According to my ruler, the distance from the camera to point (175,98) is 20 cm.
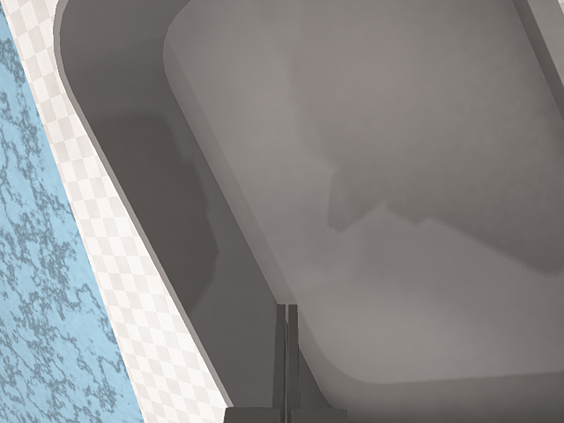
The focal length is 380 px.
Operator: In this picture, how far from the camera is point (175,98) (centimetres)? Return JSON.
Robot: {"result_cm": 20}
